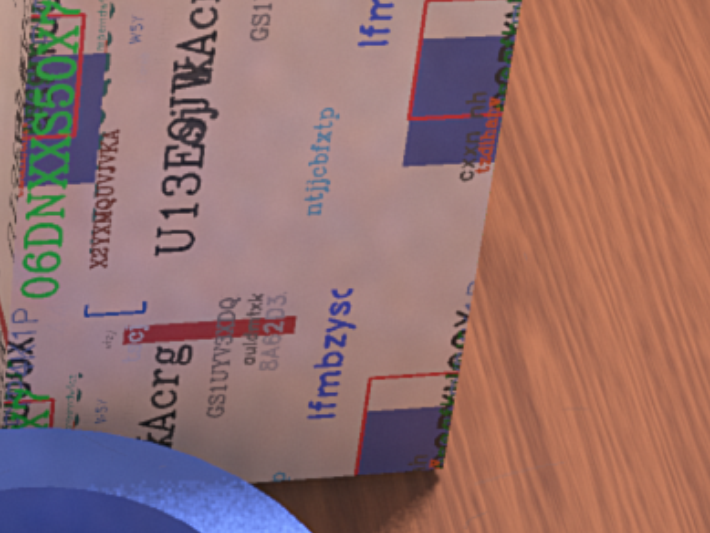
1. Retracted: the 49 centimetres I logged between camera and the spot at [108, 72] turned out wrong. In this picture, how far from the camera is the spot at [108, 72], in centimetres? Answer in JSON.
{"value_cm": 63.6}
